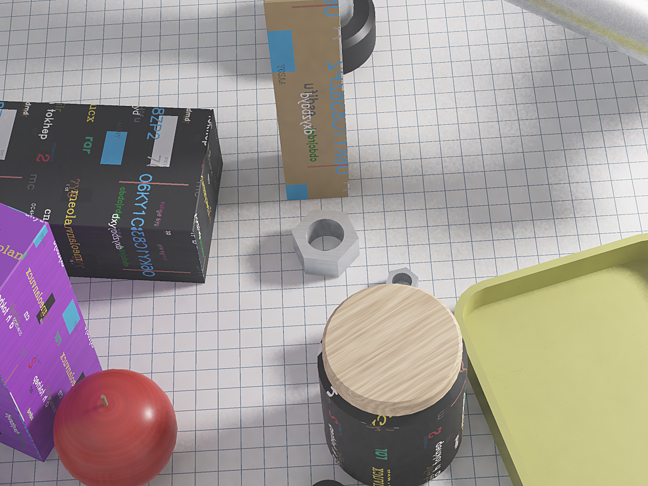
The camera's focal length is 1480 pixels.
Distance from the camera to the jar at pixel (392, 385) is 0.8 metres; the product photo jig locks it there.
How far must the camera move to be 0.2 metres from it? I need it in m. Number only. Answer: 0.6
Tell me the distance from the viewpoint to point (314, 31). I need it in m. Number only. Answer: 0.861
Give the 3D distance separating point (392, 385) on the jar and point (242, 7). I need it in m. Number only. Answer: 0.405
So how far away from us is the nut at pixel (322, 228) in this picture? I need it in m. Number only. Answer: 0.979
